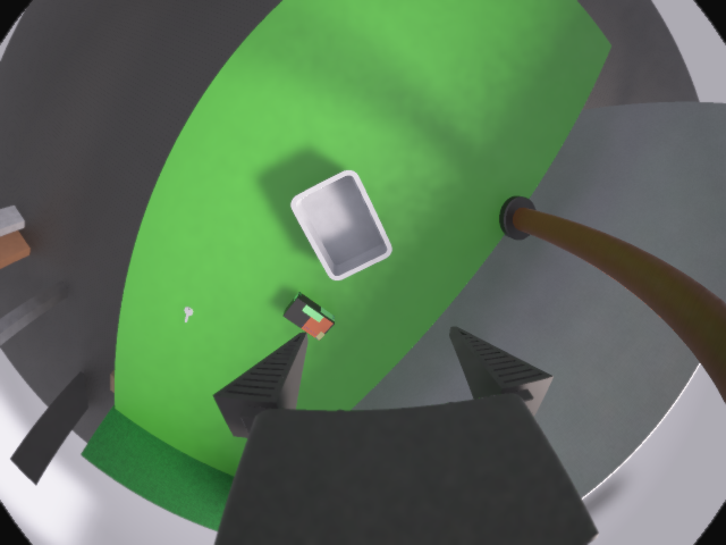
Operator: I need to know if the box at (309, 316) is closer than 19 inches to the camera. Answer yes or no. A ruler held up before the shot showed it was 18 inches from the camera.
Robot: Yes.
